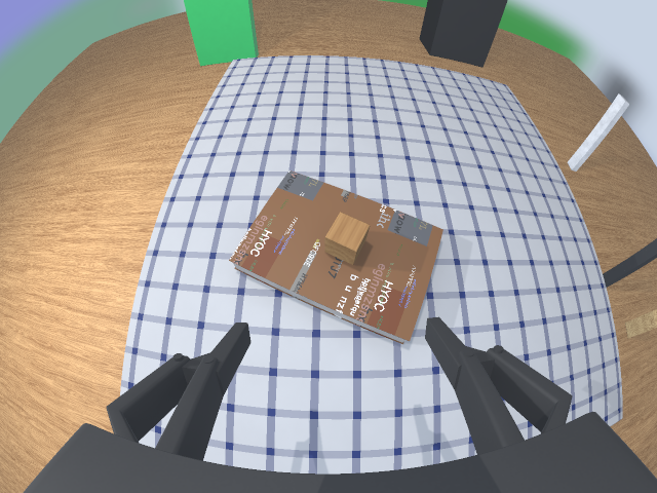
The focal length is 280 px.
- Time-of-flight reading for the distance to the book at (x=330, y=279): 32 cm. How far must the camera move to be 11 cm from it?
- Going by the figure you gave, it's 21 cm.
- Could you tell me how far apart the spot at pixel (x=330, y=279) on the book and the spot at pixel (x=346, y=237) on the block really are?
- Straight line: 5.3 cm.
